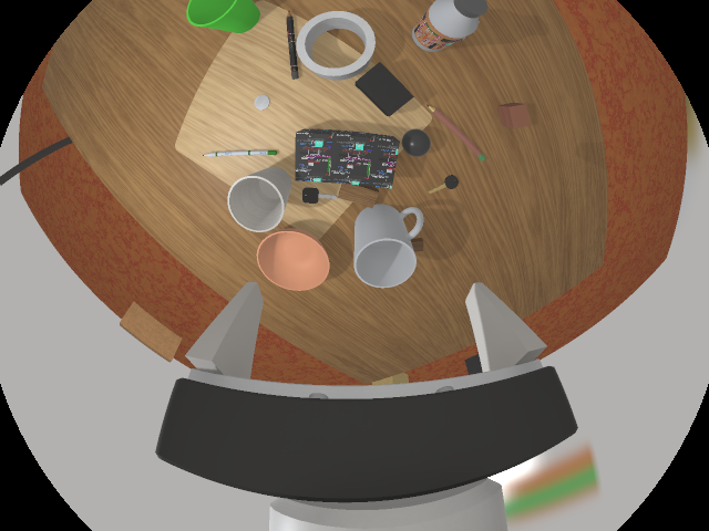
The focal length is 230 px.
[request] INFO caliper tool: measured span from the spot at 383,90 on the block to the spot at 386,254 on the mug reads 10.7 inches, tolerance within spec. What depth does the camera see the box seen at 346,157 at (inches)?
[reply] The distance from the camera to the box seen at 346,157 is 11.2 inches.
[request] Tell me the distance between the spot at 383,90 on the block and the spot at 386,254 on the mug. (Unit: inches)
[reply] Measured point to point, the spot at 383,90 on the block and the spot at 386,254 on the mug are 10.7 inches apart.
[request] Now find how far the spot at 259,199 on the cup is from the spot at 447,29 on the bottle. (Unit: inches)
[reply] In the real scene, the spot at 447,29 on the bottle and the spot at 259,199 on the cup are separated by 14.3 inches, point to point.
